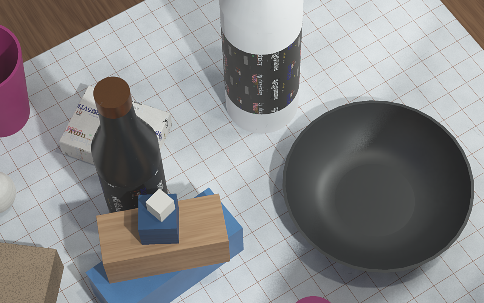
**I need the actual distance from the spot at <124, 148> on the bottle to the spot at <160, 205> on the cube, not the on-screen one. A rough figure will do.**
6 cm

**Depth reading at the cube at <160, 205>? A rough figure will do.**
93 cm

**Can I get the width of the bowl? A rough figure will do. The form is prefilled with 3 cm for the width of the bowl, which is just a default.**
18 cm

